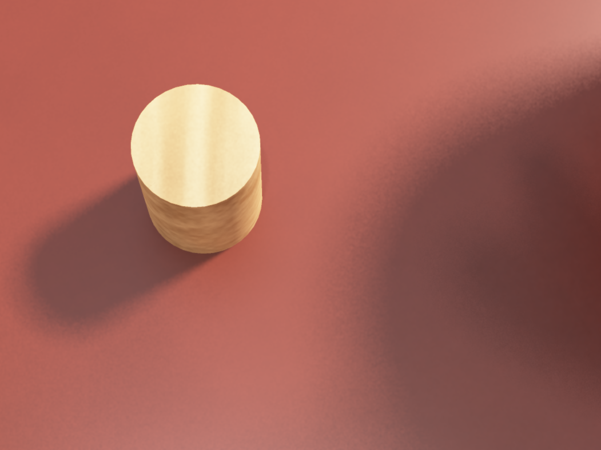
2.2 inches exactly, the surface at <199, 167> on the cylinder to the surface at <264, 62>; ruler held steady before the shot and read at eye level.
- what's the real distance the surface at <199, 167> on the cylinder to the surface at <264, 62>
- 2.2 inches, going by the figure you gave.
